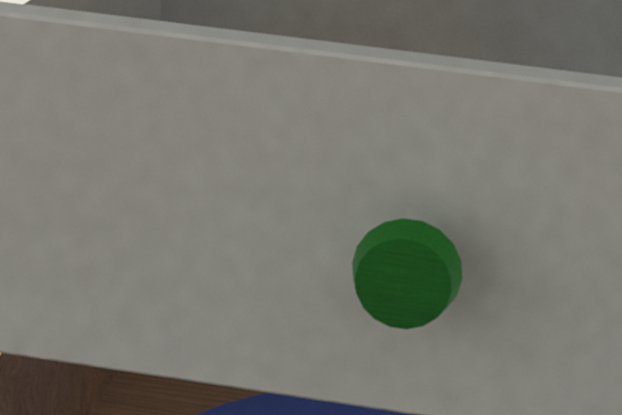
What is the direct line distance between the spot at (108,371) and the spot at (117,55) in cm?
Approx. 28.5 cm
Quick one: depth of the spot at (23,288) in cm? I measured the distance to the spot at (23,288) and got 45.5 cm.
45.5 cm
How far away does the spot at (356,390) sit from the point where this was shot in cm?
Approx. 44.8 cm
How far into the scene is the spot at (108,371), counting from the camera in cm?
Approx. 69 cm
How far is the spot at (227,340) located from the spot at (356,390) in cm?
Approx. 3.7 cm
